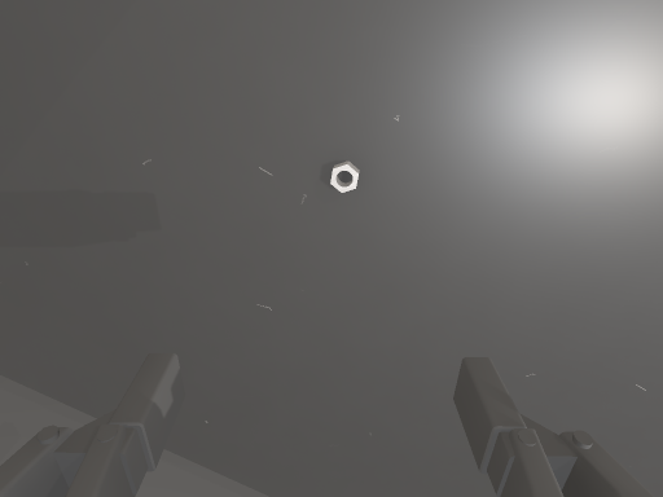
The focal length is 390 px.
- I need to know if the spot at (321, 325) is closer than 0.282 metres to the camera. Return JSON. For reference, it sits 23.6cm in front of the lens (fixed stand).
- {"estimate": true}
